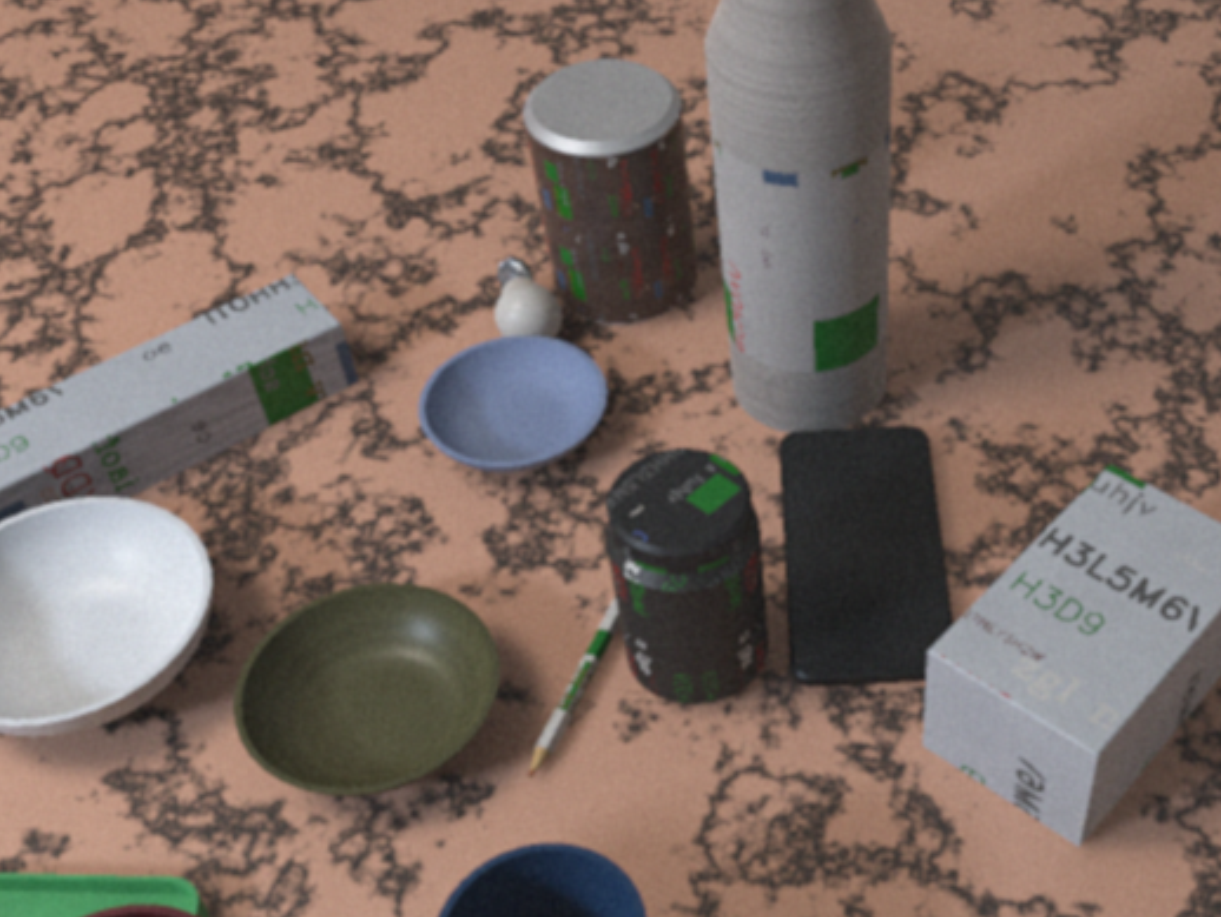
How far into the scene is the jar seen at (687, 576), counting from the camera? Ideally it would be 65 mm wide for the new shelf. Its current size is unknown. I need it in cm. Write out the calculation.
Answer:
Physical size: about 5.7 cm
Edges: (614, 581), (762, 571)
Apparent size = sqrt((762 - 614)^2 + (581 - 571)^2) = 148 px
Focal length: about 1660 px
Depth = focal length * physical size / apparent size = 1660 * 5.7 / 148 = 63.9 cm
